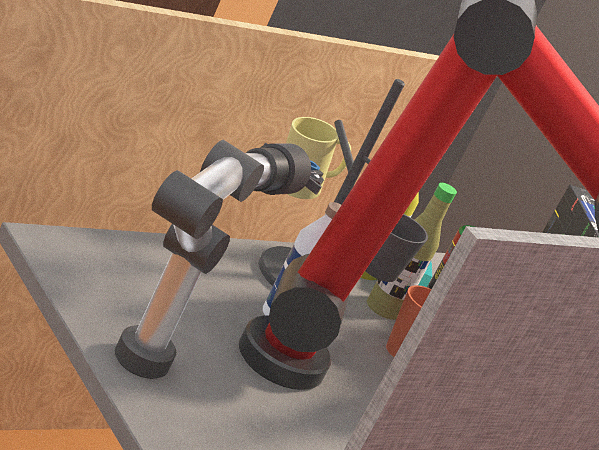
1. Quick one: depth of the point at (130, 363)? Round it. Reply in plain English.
That's 2.2 metres.
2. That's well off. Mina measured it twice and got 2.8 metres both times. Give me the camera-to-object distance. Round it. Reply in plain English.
That's given as 2.8 metres.
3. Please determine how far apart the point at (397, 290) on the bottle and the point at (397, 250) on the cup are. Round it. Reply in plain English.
It comes to 0.2 metres.
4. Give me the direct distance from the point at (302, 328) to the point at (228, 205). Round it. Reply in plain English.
It comes to 0.9 metres.
